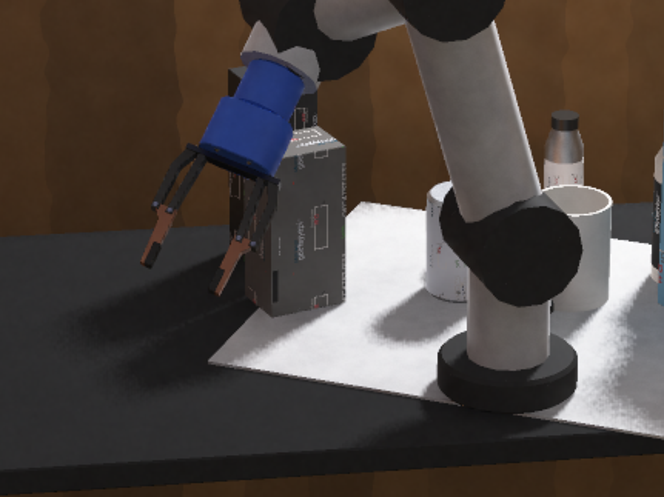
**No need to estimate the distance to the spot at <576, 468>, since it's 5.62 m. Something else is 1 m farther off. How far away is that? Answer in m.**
6.62

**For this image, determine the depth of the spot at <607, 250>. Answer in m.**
4.9

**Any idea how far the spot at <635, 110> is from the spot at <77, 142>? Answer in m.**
0.79

